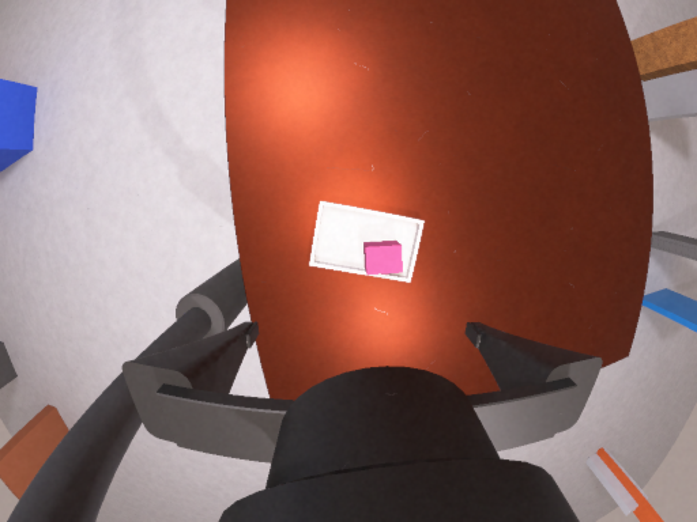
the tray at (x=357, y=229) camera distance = 42 centimetres.
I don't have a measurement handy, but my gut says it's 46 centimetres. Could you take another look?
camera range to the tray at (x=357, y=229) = 42 centimetres.
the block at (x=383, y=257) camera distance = 39 centimetres.
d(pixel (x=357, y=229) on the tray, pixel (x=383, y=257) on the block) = 6 centimetres.
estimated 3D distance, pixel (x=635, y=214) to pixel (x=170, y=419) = 77 centimetres.
